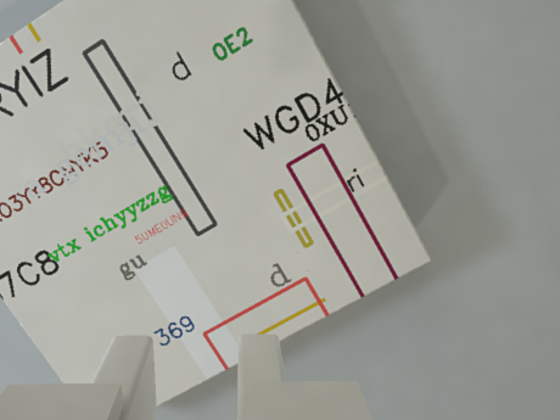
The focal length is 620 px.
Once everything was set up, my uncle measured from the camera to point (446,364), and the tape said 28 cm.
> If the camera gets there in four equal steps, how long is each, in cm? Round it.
That comes to 7 cm.
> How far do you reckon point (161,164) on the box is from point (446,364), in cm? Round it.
The segment joining point (161,164) on the box and point (446,364) has a length of 16 cm.
